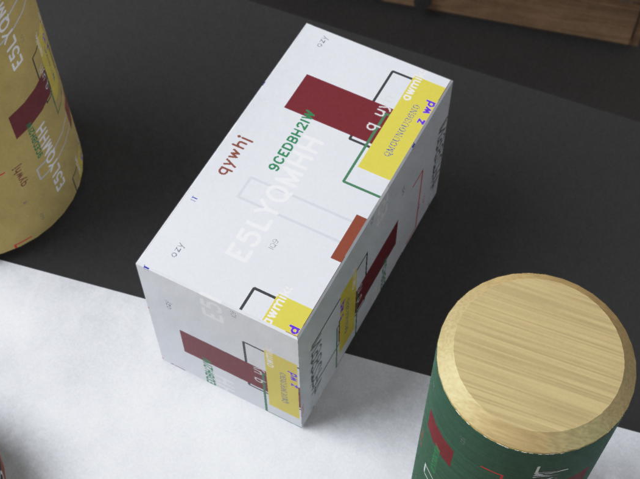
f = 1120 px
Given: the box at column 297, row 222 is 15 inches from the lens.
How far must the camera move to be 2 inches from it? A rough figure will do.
Going by the figure you gave, it's 13 inches.
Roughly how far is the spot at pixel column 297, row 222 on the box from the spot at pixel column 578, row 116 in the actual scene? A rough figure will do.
As the crow flies, the spot at pixel column 297, row 222 on the box to the spot at pixel column 578, row 116 is 7 inches.
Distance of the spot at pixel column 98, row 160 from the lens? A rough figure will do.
The range from the camera to the spot at pixel column 98, row 160 is 19 inches.
